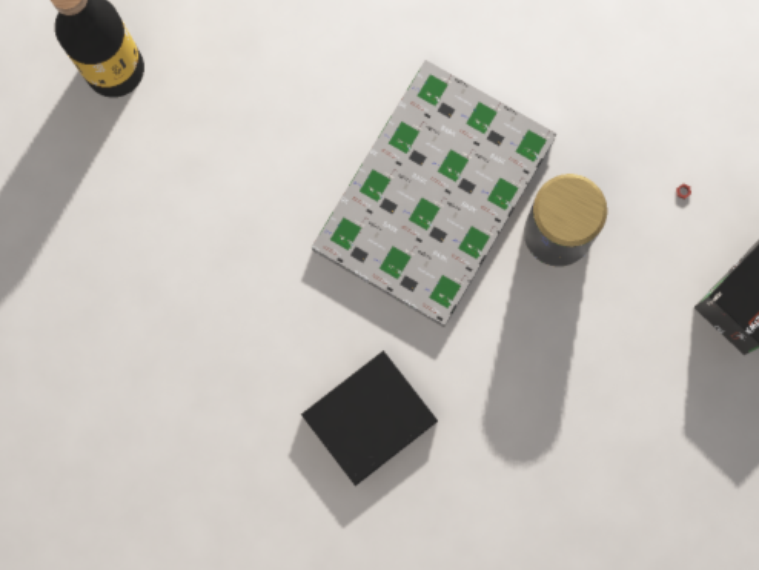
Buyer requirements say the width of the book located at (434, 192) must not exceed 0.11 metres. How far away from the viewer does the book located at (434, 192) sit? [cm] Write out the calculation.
Actual size ≈ 14.4 cm
Endpoints: (369, 154), (499, 230)
Size in pixels = √((499 − 369)² + (230 − 154)²) = 151 px
Focal length ≈ 1590 px
Distance = focal length × actual size ÷ size in pixels = 1590 × 14.4 ÷ 151 = 151.6 cm
